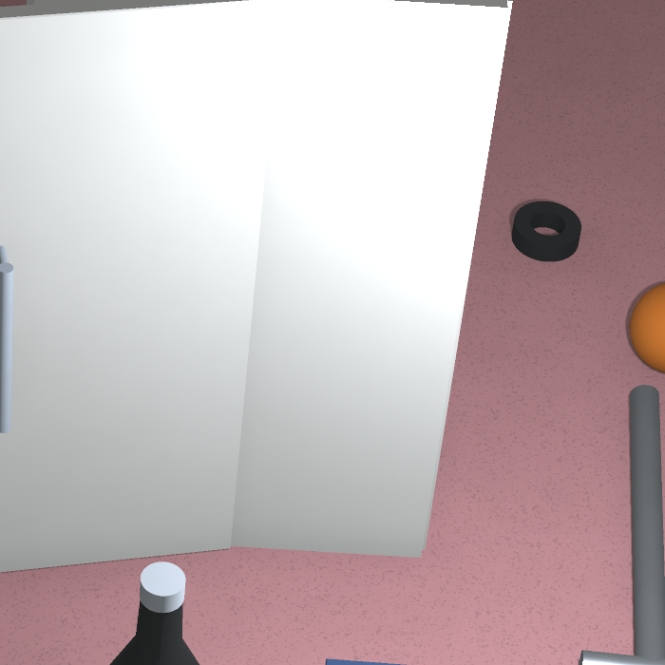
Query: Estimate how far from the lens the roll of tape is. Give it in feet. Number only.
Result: 8.7
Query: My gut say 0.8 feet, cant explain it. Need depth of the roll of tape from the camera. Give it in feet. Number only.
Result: 8.7
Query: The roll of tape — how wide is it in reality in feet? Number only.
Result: 0.2
